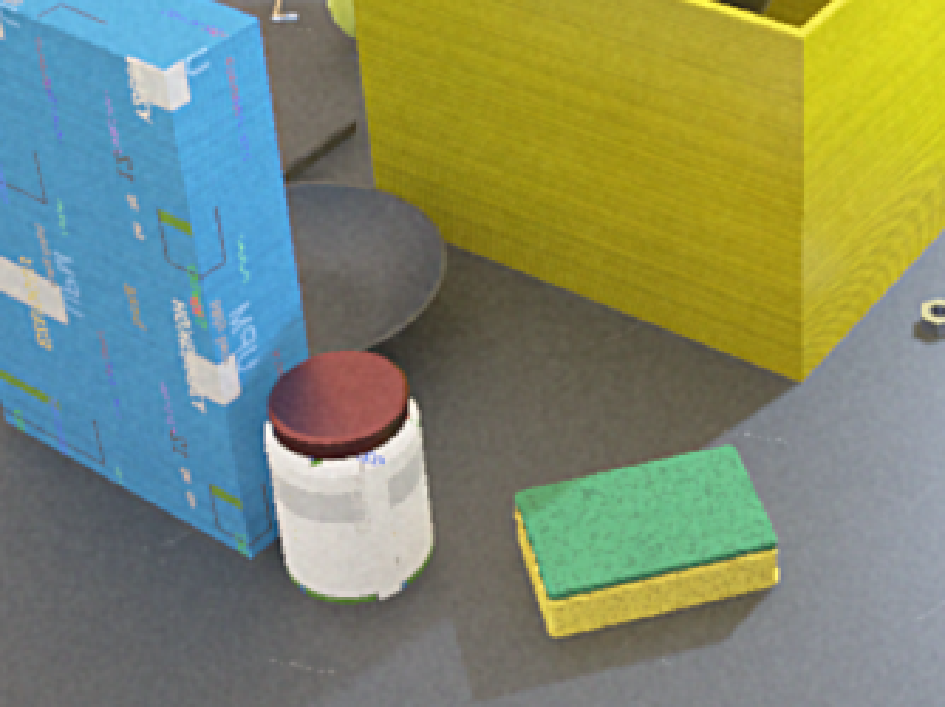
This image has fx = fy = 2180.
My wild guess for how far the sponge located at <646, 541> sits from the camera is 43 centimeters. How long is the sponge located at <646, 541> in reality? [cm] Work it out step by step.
Distance ≈ 104.6 cm
Edges: (531, 566), (762, 511)
Apparent size = √((762 - 531)² + (566 - 511)²) = 237 px
Real size = distance × apparent size / focal length = 104.6 × 237 / 2180 = 11.4 cm
